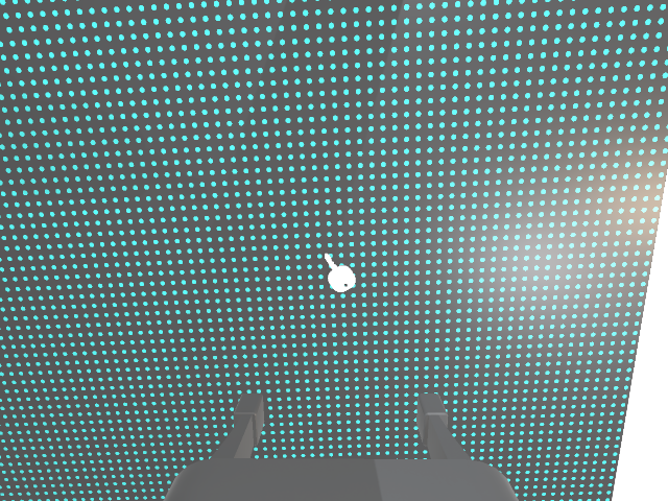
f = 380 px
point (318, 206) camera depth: 39 centimetres
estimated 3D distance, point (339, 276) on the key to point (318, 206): 7.8 centimetres
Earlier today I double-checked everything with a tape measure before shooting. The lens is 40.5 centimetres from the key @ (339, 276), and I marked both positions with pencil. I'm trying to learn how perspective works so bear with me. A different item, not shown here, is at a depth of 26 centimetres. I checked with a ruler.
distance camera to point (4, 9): 34.8 centimetres
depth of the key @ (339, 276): 40.5 centimetres
